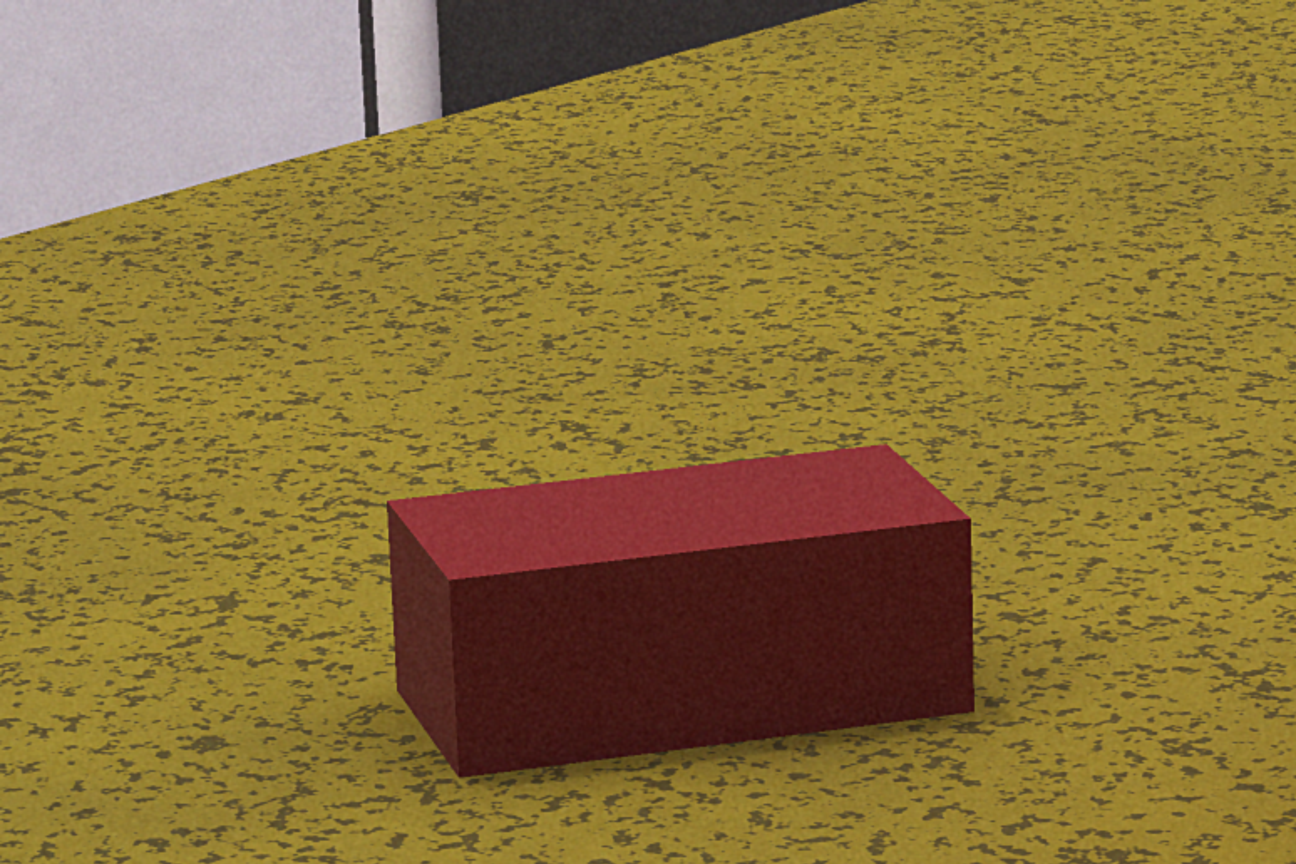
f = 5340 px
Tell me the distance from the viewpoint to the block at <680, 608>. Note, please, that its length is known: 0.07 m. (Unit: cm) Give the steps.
True size ≈ 7.0 cm, as given
Endpoints: (393, 642), (971, 576)
Size in pixels = √((971 − 393)² + (642 − 576)²) = 582 px
Depth = focal length × true size / size in pixels = 5340 × 7.0 / 582 = 64.2 cm
